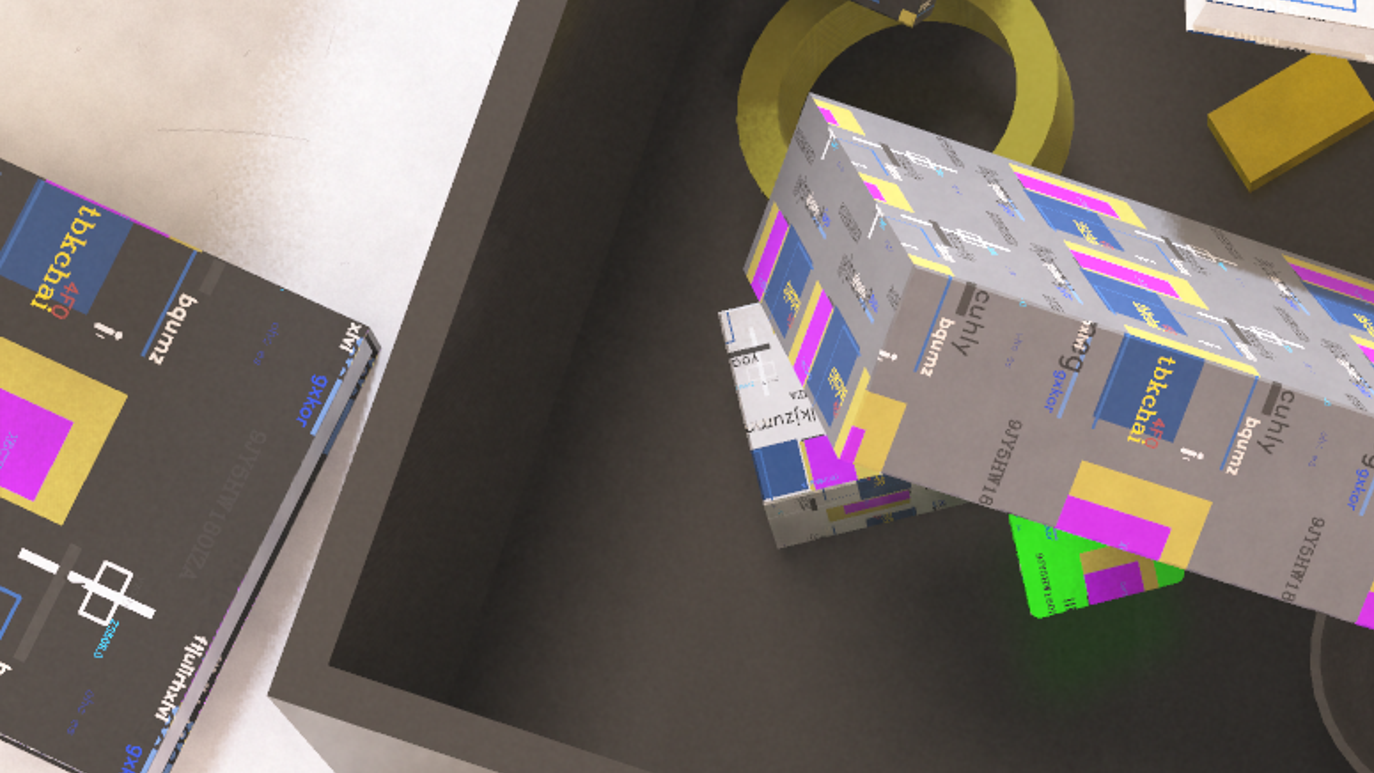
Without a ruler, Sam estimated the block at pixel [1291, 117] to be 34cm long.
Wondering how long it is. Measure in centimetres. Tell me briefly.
Somewhere around 5cm.
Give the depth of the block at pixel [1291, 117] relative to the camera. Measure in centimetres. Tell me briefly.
Somewhere near 190cm.
